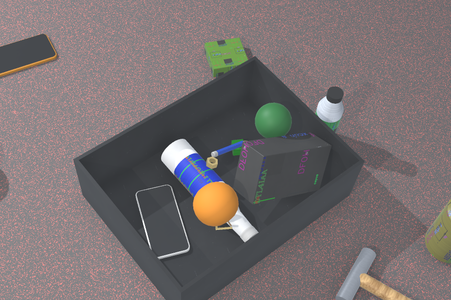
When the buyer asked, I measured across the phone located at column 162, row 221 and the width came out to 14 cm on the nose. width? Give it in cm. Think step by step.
Real size ≈ 14.0 cm (given)
No estimate is needed, so the answer is 14.0 cm.
